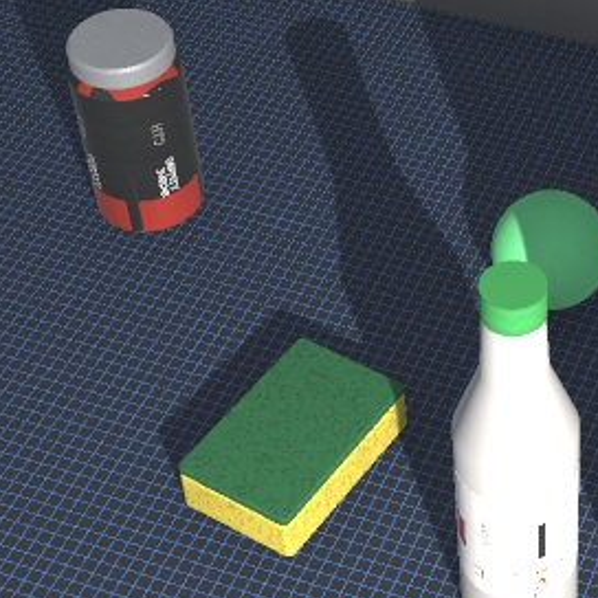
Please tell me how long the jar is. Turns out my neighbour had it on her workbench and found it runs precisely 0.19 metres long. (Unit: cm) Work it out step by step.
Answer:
Real size = 19.0 cm (as stated)
Answer: 19.0 cm
